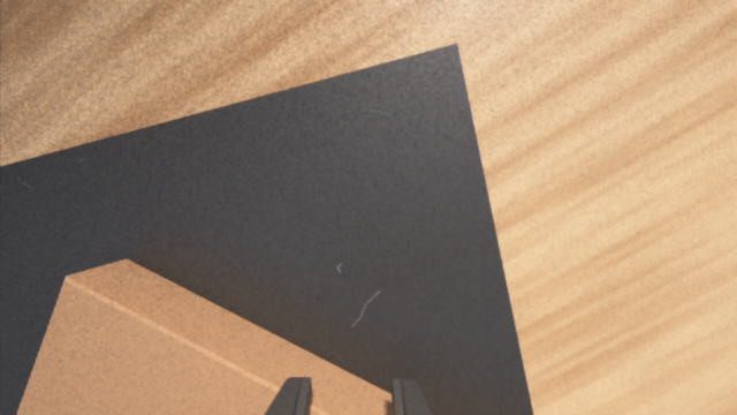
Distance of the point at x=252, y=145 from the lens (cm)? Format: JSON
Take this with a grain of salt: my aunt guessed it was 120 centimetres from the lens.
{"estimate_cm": 11}
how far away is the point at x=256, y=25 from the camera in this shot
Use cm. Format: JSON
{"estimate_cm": 11}
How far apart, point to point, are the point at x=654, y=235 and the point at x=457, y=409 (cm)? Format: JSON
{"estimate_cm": 7.5}
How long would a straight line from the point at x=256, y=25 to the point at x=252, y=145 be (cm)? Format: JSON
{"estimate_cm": 3.6}
